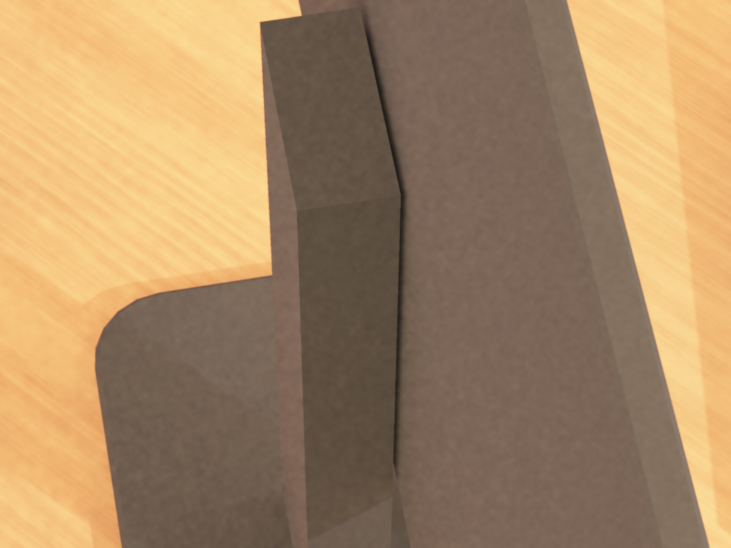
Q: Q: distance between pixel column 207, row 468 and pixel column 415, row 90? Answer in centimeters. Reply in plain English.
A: Somewhere around 33.5 cm.
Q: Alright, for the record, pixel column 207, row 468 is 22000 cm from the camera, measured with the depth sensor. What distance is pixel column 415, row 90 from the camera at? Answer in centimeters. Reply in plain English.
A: The depth is 63.5 cm.
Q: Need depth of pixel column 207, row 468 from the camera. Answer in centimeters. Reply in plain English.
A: 22000 cm can't be right. It looks like about 94.8 cm.
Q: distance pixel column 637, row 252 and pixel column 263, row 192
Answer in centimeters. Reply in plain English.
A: Somewhere around 13.2 cm.
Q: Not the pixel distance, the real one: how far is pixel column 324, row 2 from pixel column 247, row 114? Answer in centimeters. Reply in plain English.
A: I'd say 21.4 cm.
